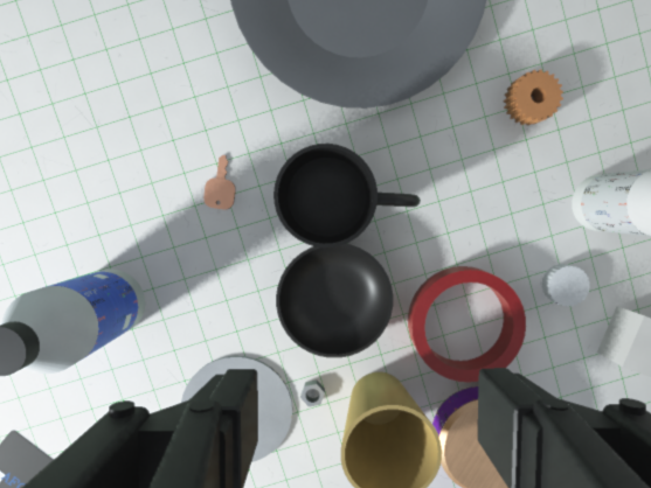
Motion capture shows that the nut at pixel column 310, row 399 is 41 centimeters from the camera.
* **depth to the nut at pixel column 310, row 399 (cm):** 41
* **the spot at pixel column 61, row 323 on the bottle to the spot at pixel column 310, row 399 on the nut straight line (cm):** 21
